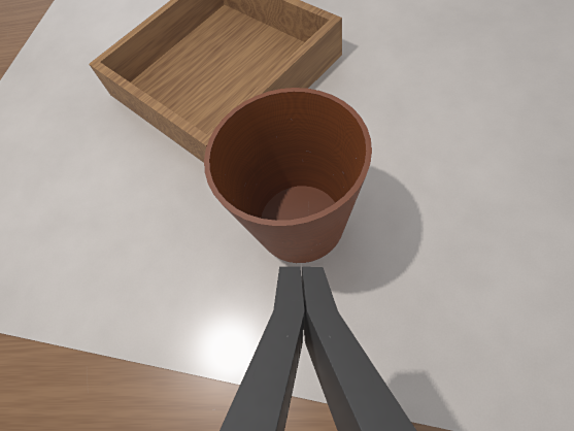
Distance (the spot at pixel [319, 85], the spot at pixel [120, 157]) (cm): 19
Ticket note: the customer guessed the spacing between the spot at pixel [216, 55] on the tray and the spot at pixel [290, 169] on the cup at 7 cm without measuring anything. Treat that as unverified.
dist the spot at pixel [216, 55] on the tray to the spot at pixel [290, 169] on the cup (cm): 17
